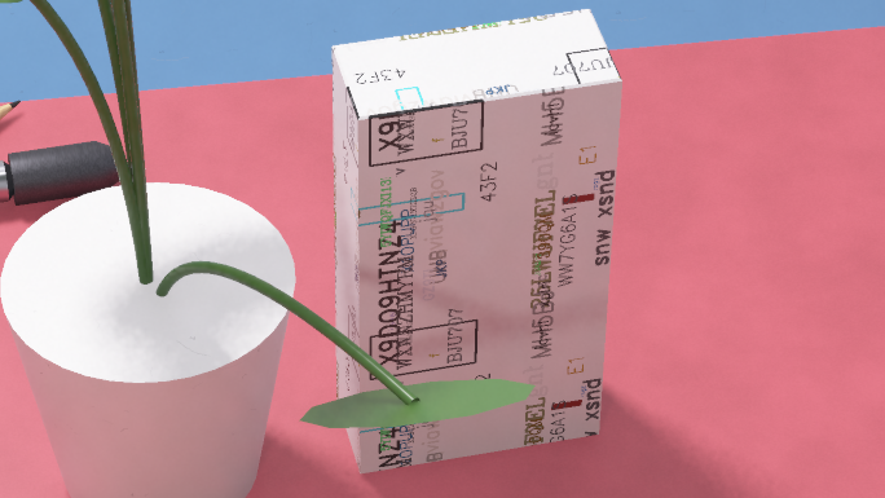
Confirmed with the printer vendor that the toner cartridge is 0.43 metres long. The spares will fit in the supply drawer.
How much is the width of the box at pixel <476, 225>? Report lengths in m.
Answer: About 0.093 metres.
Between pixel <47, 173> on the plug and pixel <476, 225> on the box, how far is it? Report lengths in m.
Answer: About 0.227 metres.
